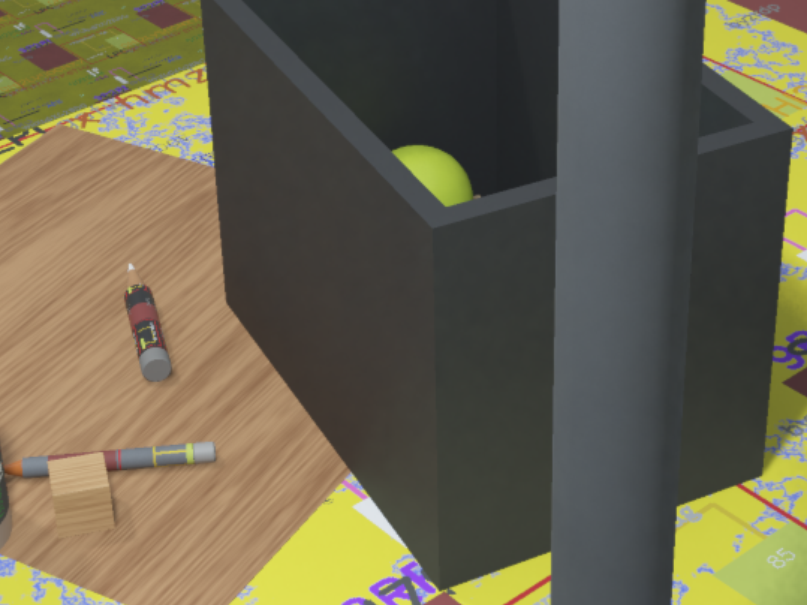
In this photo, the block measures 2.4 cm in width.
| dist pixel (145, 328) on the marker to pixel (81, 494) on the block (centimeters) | 13.2 |
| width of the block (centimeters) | 2.4 |
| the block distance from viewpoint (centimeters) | 82.3 |
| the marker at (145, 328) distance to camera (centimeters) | 93.9 |
